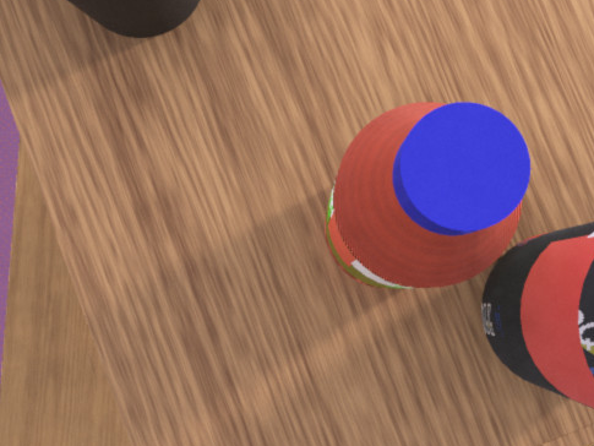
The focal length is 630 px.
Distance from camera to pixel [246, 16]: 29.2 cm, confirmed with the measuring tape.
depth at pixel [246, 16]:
29.2 cm
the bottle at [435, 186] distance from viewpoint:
14.4 cm
